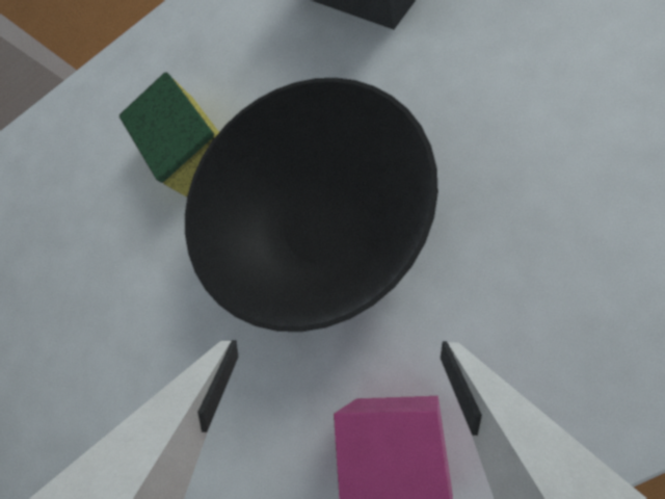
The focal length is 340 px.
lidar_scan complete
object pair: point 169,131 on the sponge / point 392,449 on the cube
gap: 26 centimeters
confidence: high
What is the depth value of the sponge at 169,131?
26.4 centimeters.
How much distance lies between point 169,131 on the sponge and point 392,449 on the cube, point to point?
26 centimeters.
